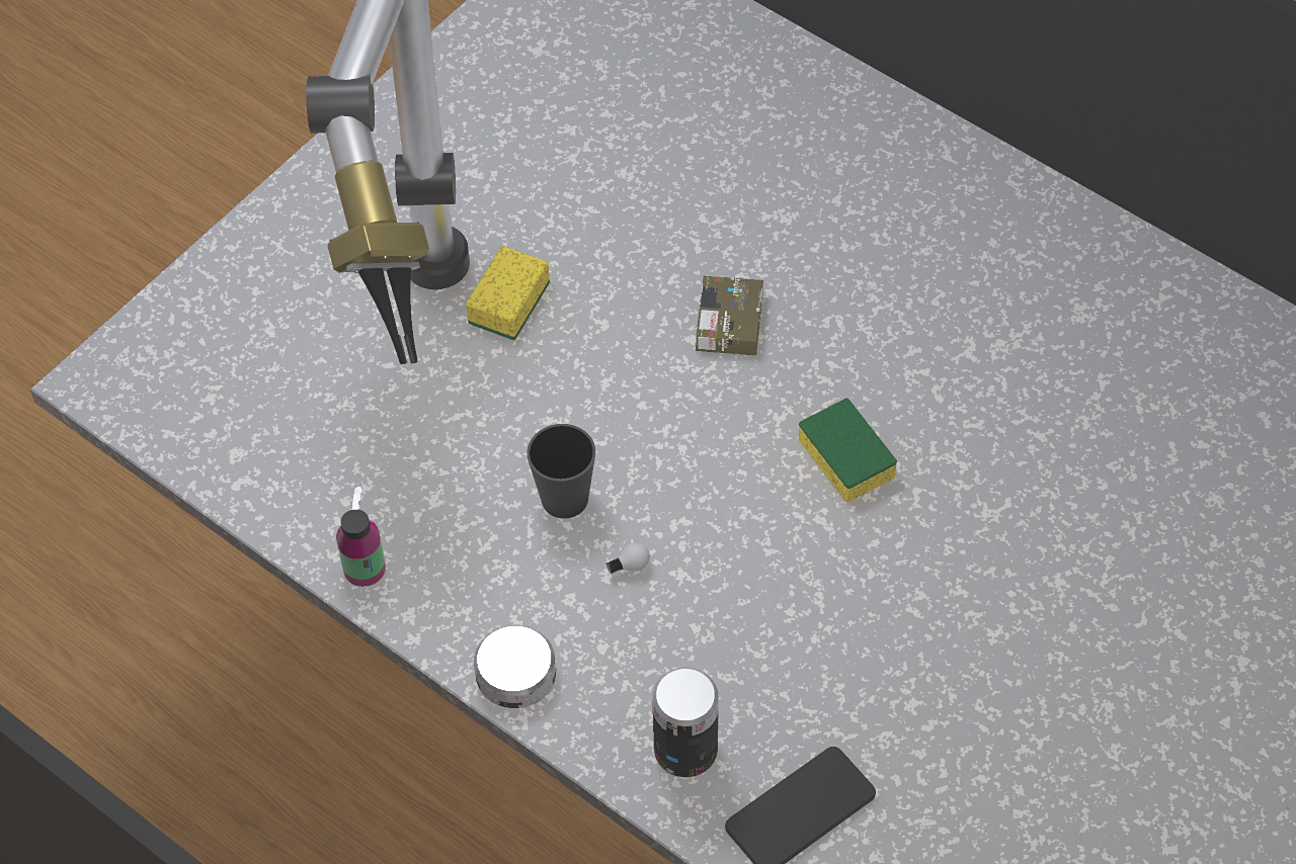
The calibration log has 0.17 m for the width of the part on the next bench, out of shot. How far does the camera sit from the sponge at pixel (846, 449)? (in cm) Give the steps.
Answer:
Real size ≈ 7.4 cm
Endpoints: (821, 469), (873, 430)
Size in the image = √((873 - 821)² + (469 - 430)²) = 65 px
Focal length ≈ 2580 px
Distance = focal length · real size / size in the image = 2580 · 7.4 / 65 = 293.7 cm
